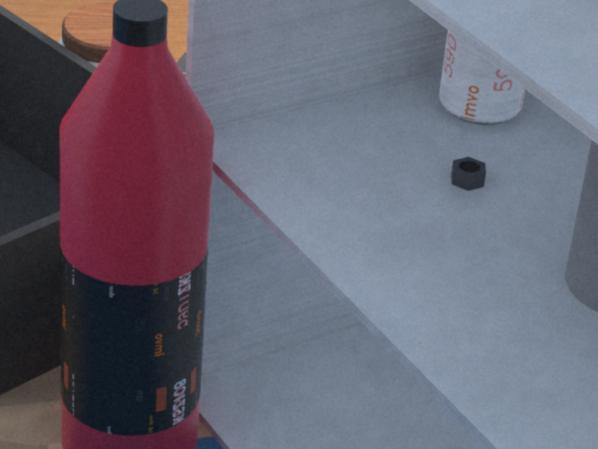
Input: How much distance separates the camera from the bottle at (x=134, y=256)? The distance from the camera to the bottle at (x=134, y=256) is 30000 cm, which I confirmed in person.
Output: It looks closer to 99.1 cm, so I'd double-check that 30000 cm.
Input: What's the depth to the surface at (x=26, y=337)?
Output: 114.2 cm.
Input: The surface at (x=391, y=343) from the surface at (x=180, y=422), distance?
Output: 22.5 cm.
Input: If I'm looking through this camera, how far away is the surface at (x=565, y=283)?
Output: 95.5 cm.
